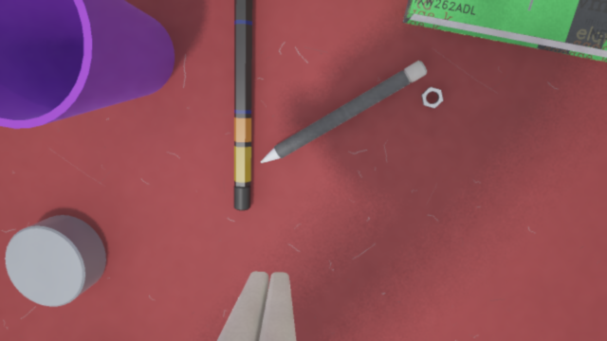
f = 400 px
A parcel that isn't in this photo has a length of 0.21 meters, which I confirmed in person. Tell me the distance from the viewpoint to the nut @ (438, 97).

0.214 meters

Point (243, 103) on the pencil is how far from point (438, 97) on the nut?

0.105 meters

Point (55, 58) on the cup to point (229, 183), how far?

0.11 meters

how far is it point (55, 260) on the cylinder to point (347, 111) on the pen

0.194 meters

